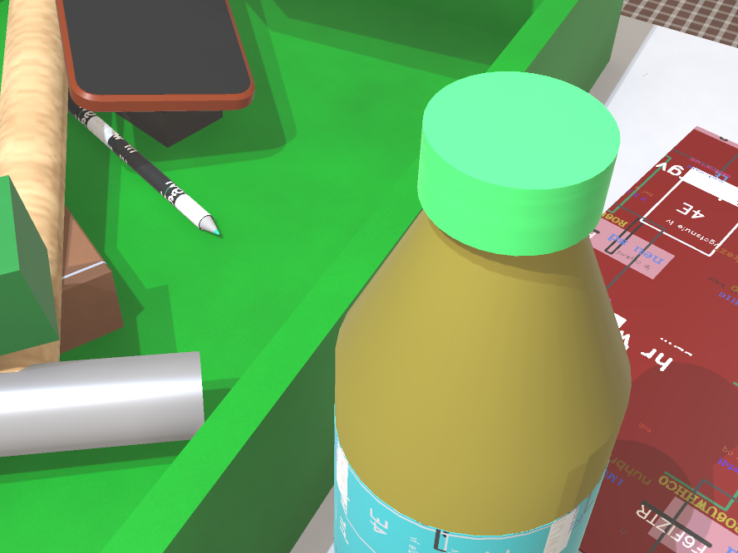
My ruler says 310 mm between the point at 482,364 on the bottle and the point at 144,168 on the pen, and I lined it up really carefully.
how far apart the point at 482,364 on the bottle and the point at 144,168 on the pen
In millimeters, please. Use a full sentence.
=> From the point at 482,364 on the bottle to the point at 144,168 on the pen it is 310 mm.
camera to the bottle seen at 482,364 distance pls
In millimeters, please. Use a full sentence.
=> The z-distance from the camera to the bottle seen at 482,364 is 182 mm.
